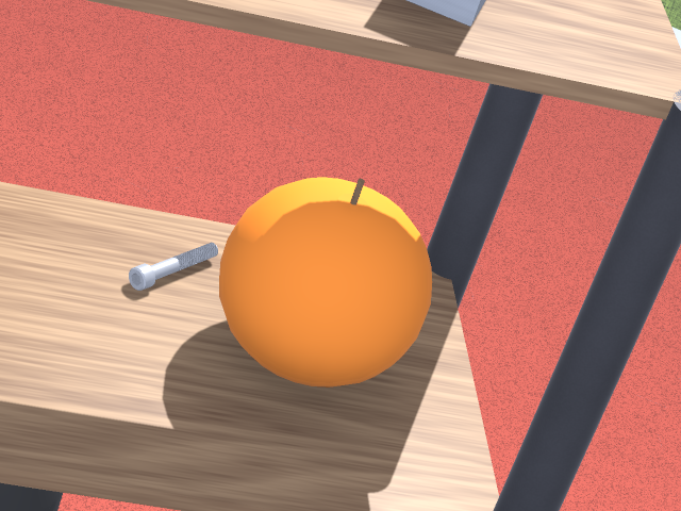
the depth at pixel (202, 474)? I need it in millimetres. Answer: 804 mm
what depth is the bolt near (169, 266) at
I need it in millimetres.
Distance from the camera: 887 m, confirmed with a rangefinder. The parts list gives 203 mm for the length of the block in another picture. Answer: That 887 m doesn't fit this picture. I'd estimate 887 mm.
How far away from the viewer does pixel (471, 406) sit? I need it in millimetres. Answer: 882 mm
